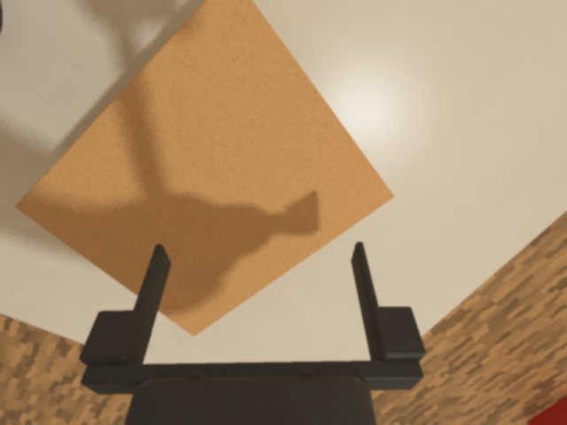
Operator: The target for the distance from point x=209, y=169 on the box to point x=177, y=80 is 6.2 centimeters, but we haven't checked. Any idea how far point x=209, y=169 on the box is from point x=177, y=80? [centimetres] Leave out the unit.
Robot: 4.6
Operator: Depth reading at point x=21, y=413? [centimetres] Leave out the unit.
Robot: 162.8
